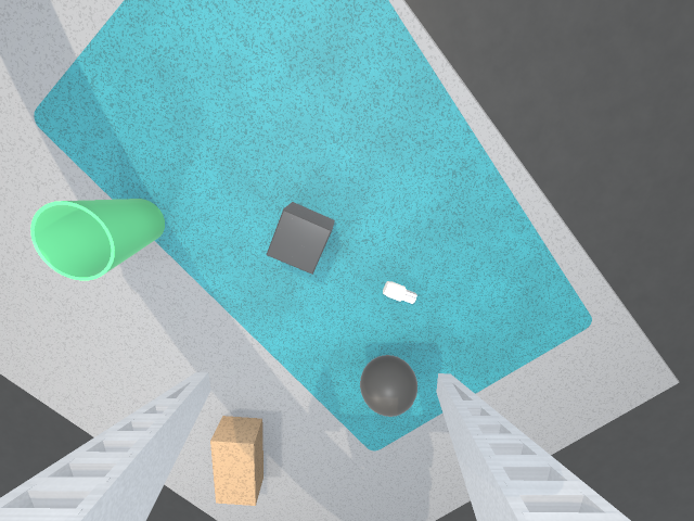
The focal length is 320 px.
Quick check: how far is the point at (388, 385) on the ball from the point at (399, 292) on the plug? 10.1 cm.
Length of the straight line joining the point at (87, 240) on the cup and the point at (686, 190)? 155.5 cm.
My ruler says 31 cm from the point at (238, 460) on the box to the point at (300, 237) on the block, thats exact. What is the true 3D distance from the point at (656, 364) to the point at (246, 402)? 52.5 cm.
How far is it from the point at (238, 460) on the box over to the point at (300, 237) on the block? 31 cm.
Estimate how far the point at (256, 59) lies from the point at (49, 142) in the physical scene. 23.2 cm.
